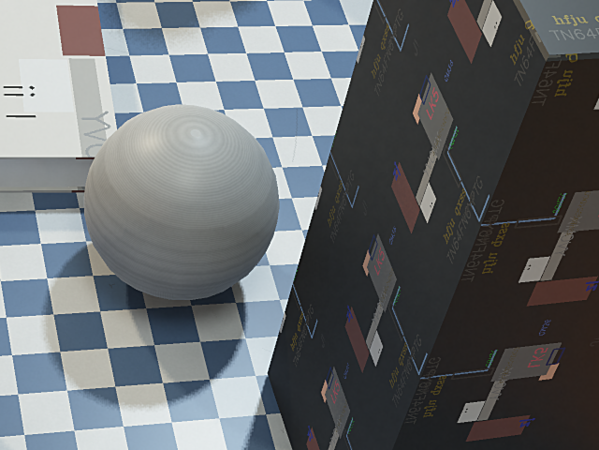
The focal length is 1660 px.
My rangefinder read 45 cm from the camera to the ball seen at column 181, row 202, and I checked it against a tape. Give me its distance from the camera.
45 cm
